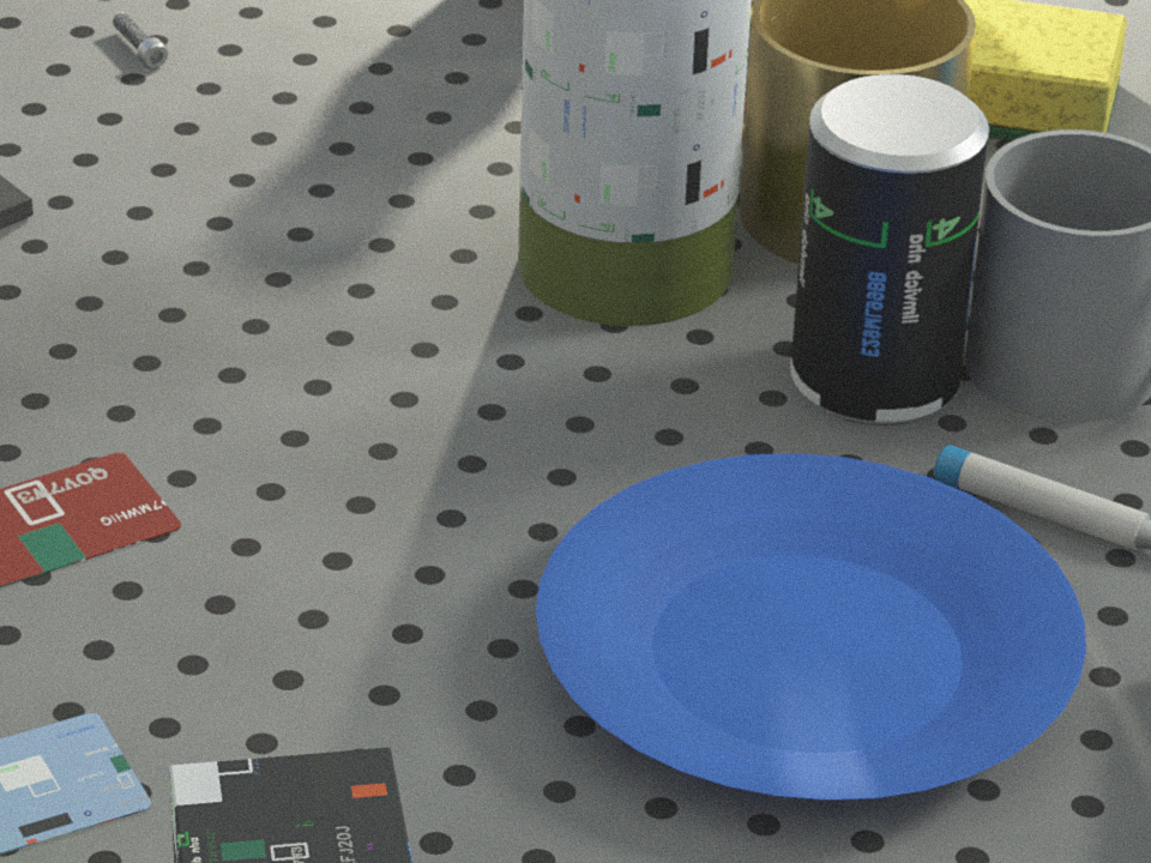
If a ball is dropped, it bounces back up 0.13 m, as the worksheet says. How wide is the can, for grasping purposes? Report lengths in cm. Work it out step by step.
Depth ≈ 136.2 cm
Edges: (800, 240), (973, 260)
Apparent size = √((973 − 800)² + (260 − 240)²) = 174 px
Focal length ≈ 3620 px
Real size = depth × apparent size ÷ focal length = 136.2 × 174 ÷ 3620 = 6.5 cm
